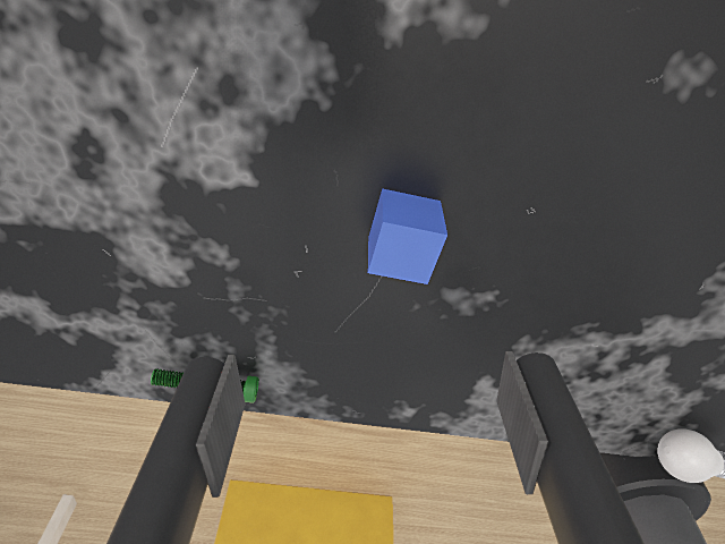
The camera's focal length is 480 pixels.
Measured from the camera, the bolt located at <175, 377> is 279 mm away.
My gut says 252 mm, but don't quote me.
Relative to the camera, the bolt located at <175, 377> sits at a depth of 279 mm.
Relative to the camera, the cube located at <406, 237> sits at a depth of 192 mm.
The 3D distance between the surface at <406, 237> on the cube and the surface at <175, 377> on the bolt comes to 172 mm.
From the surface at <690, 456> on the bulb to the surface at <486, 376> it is 137 mm.
